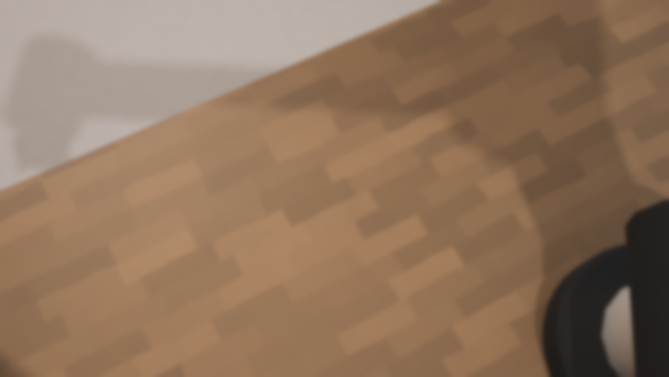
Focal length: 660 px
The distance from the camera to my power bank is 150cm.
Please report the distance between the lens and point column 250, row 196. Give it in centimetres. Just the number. 46.4
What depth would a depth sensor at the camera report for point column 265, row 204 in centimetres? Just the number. 46.2
